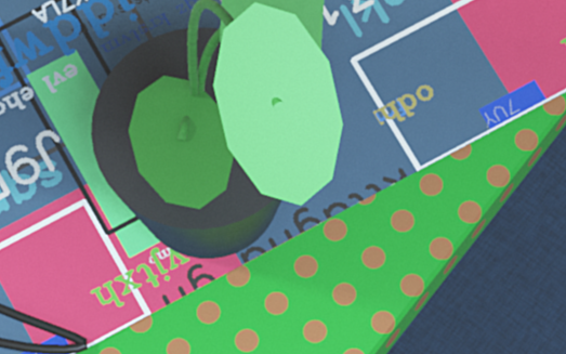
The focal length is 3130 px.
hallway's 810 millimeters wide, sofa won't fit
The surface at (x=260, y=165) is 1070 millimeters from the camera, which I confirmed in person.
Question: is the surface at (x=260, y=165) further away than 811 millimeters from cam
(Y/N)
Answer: Y.

